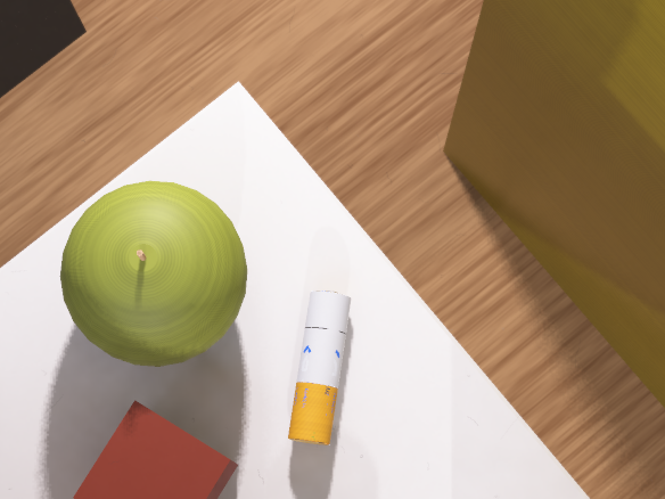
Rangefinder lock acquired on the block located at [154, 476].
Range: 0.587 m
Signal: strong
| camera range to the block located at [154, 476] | 0.587 m |
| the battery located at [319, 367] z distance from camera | 0.623 m |
